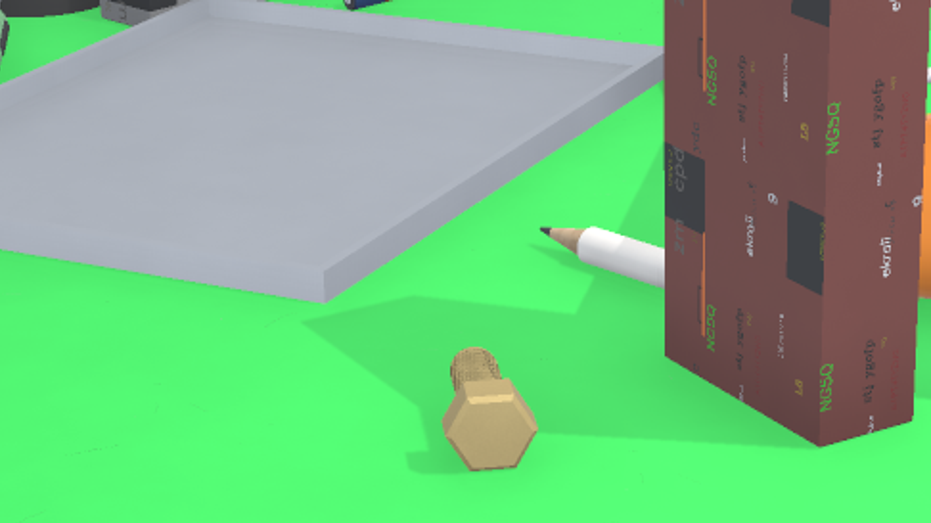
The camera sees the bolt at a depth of 0.772 meters.
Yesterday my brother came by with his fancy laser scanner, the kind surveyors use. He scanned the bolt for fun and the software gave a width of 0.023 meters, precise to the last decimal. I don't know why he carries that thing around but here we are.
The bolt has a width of 0.023 meters.
